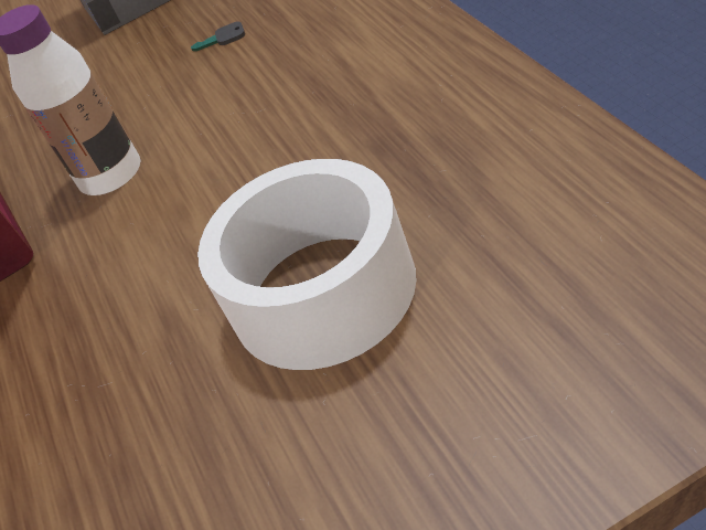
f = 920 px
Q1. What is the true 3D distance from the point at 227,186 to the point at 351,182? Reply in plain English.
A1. A string stretched from the point at 227,186 to the point at 351,182 would measure 12.9cm.

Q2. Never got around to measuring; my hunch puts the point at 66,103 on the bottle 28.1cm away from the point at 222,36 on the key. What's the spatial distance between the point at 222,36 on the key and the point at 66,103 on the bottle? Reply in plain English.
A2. The distance from the point at 222,36 on the key to the point at 66,103 on the bottle is 17cm.

